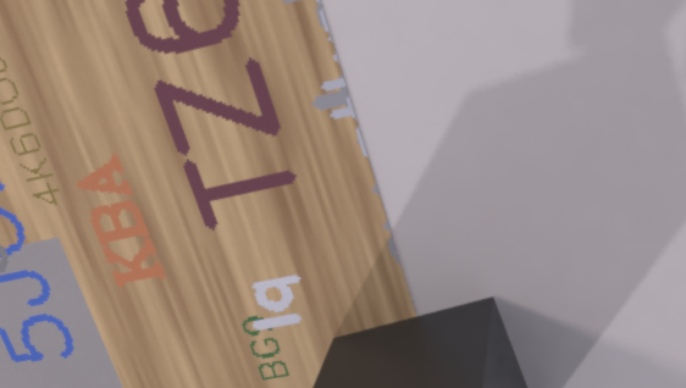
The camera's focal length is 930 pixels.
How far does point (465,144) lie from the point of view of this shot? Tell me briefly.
The depth is 14.4 centimetres.
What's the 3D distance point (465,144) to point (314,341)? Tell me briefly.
Straight line: 4.5 centimetres.
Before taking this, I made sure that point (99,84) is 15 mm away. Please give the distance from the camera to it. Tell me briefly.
It looks closer to 15.3 centimetres, so I'd double-check that 15 mm.
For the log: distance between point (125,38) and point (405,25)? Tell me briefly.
roughly 4.5 centimetres
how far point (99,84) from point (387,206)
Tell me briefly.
It comes to 5 centimetres.
